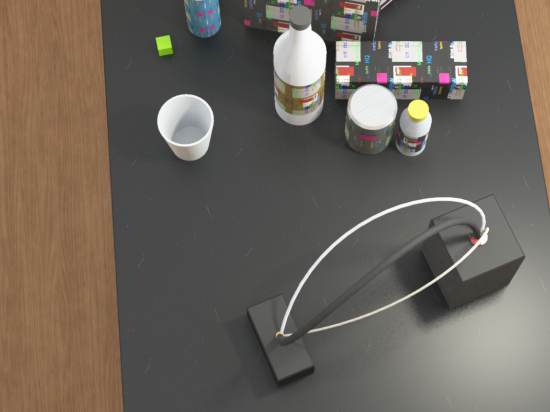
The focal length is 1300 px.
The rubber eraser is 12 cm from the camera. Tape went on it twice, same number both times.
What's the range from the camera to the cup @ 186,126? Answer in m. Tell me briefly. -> Depth: 2.03 meters.
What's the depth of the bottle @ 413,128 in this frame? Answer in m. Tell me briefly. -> I'd say 1.92 meters.
